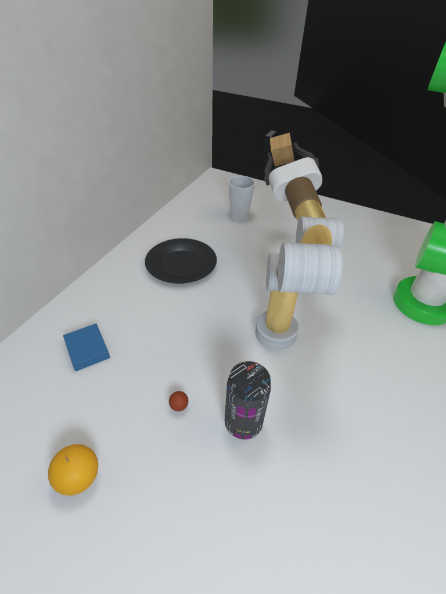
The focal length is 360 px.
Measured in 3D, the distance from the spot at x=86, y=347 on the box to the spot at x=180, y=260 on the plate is 32.3 cm.
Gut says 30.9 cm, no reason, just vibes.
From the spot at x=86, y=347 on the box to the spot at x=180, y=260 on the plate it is 32.3 cm.
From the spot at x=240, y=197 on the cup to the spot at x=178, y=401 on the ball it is 58.6 cm.
